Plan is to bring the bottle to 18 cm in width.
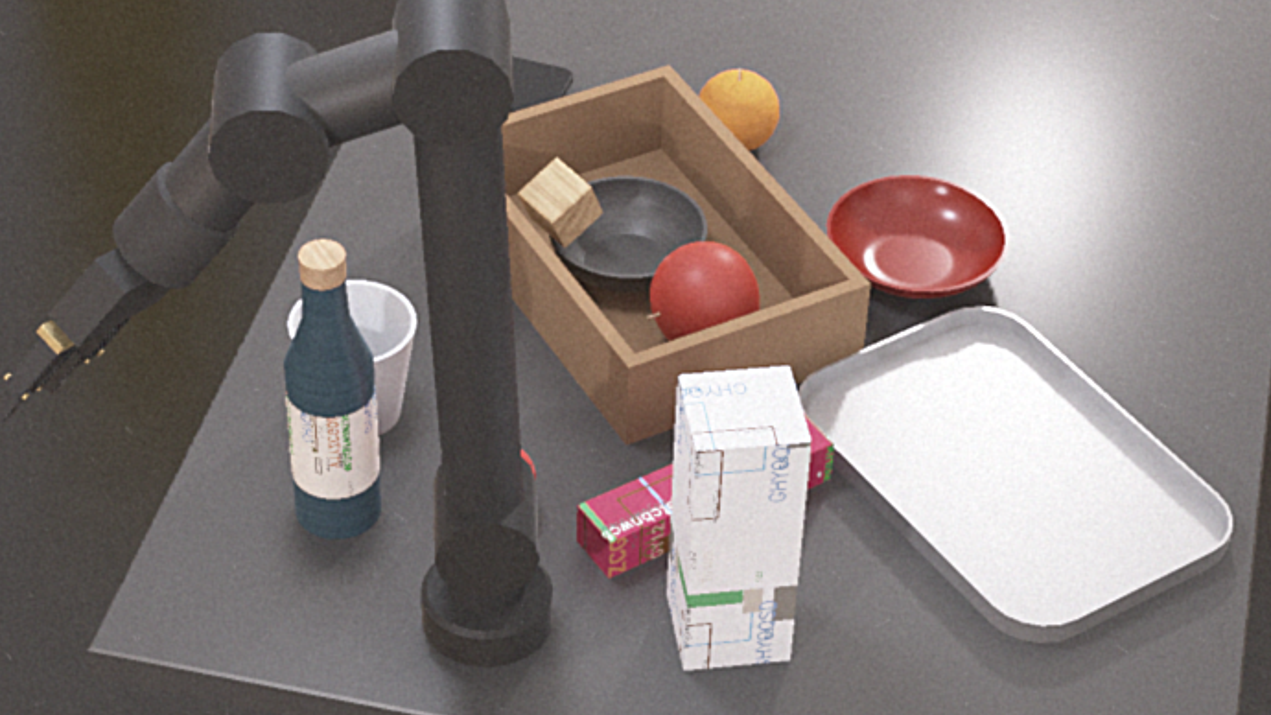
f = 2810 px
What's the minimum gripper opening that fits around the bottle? Just about 6 cm.
